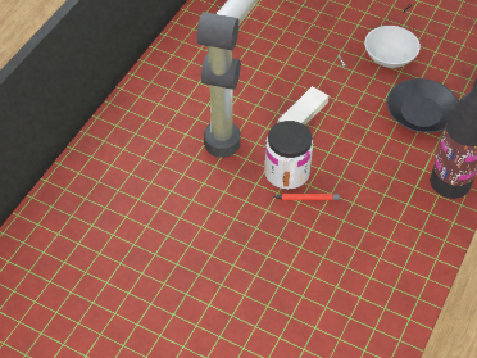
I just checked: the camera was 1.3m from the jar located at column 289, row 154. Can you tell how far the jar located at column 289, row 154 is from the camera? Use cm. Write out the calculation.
Distance = 130.0 cm (your figure)
There's nothing to calculate: the depth is 130.0 cm.
